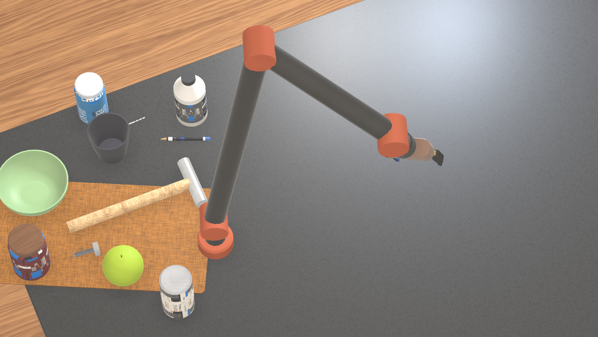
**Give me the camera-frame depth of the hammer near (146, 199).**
approximately 4.42 meters

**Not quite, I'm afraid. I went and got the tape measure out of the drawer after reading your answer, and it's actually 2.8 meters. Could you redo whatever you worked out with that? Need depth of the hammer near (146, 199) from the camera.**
2.8 meters

